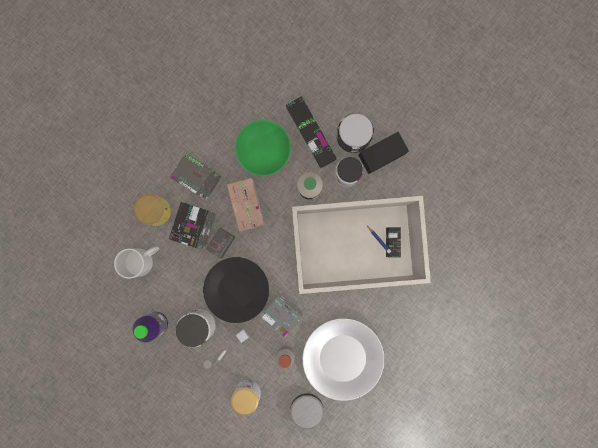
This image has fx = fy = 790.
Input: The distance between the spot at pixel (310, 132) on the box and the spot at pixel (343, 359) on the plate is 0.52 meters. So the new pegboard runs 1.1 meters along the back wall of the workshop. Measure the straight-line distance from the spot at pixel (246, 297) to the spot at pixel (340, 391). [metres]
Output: 0.3 meters.
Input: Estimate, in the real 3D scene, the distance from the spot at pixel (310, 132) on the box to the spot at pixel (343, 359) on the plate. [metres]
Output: 0.52 meters.
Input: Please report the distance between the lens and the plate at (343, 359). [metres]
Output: 1.79 meters.
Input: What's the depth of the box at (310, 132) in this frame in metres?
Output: 1.77 meters.
